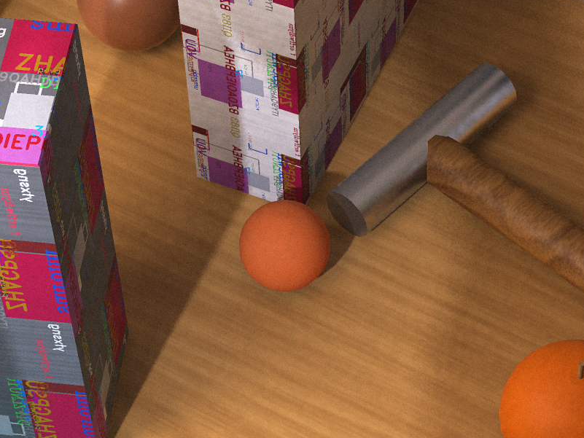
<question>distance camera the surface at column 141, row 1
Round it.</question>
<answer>approx. 104 cm</answer>
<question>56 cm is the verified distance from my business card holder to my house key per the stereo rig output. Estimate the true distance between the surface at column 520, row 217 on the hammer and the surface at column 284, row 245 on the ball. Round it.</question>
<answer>approx. 11 cm</answer>
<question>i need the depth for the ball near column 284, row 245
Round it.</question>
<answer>approx. 95 cm</answer>
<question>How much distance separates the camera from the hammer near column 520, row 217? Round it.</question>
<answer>approx. 98 cm</answer>
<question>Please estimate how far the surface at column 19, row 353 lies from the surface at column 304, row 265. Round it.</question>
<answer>approx. 15 cm</answer>
